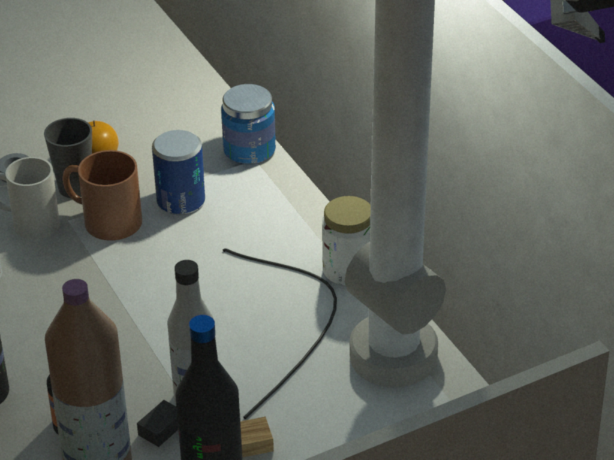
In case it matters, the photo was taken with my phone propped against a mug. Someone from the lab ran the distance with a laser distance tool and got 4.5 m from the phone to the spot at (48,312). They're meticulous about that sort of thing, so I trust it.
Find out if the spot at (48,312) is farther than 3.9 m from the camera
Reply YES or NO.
YES.
